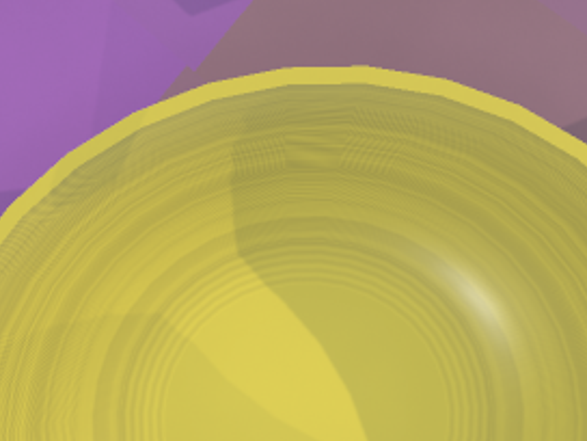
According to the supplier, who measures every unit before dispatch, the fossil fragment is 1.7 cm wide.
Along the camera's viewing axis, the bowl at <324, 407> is 23 cm out.
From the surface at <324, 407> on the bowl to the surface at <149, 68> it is 9 cm.
